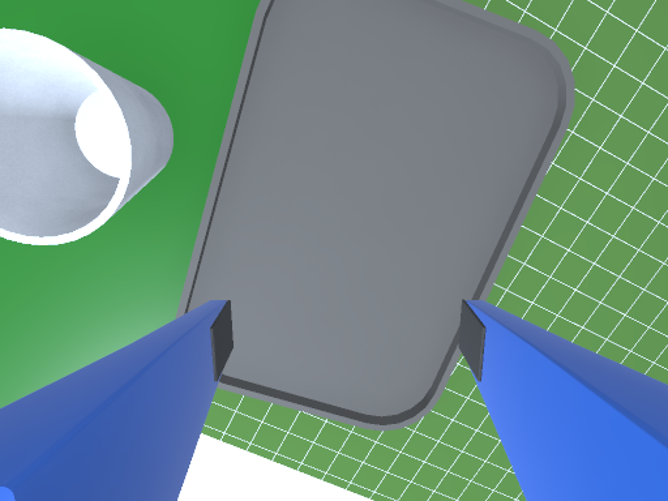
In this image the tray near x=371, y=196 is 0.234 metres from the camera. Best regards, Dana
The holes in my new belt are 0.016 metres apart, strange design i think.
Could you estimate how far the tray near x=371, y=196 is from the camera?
You said it's 0.234 metres.

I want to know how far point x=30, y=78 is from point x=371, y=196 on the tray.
It comes to 0.155 metres.

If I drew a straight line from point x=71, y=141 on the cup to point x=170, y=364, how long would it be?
Straight line: 0.181 metres.

